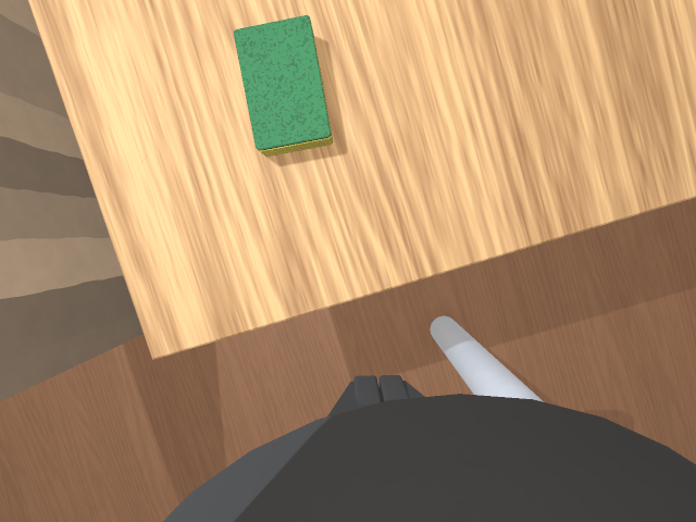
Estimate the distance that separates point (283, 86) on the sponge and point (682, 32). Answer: The Euclidean distance from point (283, 86) on the sponge to point (682, 32) measures 397 millimeters.
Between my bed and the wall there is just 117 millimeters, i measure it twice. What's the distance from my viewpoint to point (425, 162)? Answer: The camera sees point (425, 162) at a depth of 396 millimeters.
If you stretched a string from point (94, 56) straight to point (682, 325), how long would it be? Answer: The direct distance between point (94, 56) and point (682, 325) works out to 1661 millimeters.
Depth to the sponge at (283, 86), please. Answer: The z-distance from the camera to the sponge at (283, 86) is 359 millimeters.
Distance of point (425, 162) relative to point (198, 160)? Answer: Between point (198, 160) and point (425, 162), the distance is 236 millimeters.
